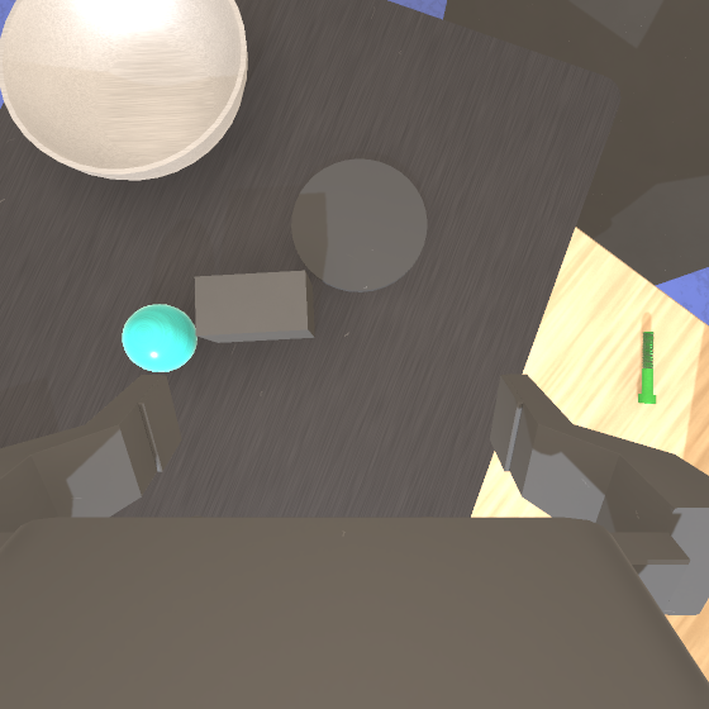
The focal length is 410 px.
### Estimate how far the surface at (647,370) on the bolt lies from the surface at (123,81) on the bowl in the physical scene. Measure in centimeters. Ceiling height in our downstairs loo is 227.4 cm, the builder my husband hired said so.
38.2

